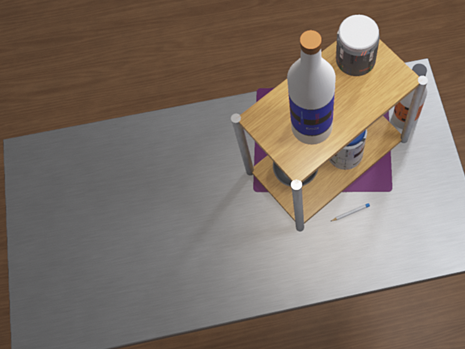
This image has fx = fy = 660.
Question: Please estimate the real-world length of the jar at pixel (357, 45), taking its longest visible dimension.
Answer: approximately 0.115 m

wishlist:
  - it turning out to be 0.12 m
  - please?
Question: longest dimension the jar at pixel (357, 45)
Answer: approximately 0.115 m

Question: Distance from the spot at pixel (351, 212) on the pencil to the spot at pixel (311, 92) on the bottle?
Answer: approximately 0.493 m

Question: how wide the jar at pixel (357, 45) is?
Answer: approximately 0.073 m

